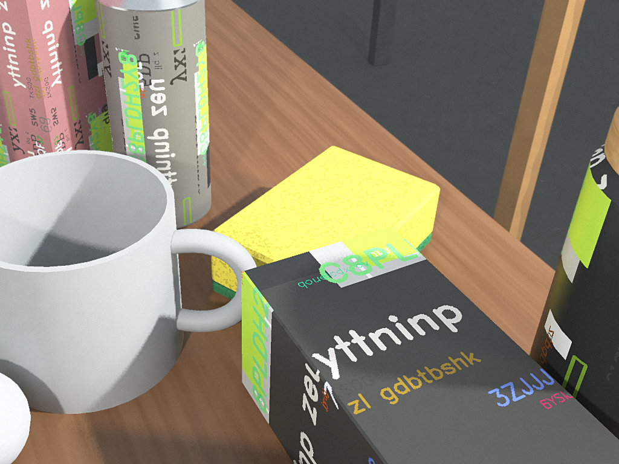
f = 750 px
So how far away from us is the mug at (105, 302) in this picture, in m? The distance from the camera to the mug at (105, 302) is 0.29 metres.
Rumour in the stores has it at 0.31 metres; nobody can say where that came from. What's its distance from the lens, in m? The depth at the mug at (105, 302) is 0.29 metres.
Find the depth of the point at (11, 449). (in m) The depth of the point at (11, 449) is 0.28 metres.
